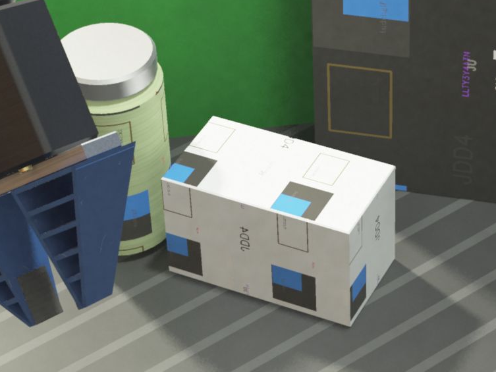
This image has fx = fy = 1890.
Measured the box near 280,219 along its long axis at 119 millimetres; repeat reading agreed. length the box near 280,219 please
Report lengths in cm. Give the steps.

True span = 11.9 cm (given)
Answer: 11.9 cm
